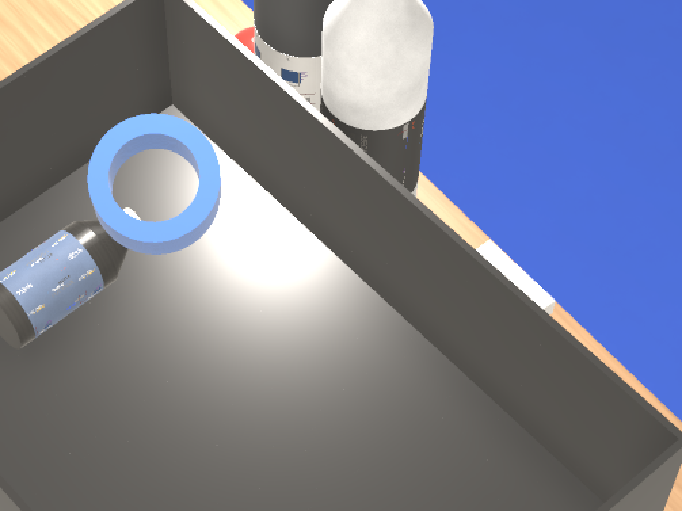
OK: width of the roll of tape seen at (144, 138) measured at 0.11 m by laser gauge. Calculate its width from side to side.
0.11 m.
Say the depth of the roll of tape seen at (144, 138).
Roughly 1.61 m.
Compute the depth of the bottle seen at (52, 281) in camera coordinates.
Roughly 1.61 m.
